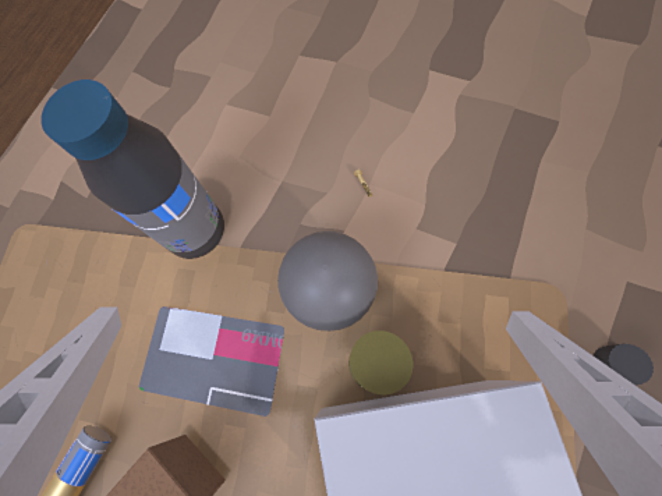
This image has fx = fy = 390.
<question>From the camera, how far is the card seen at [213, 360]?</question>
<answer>Its depth is about 0.238 meters.</answer>
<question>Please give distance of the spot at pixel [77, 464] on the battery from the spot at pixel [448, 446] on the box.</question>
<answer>~0.199 meters</answer>
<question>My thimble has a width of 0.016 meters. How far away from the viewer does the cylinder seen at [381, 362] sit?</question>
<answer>It's roughly 0.195 meters from the lens.</answer>
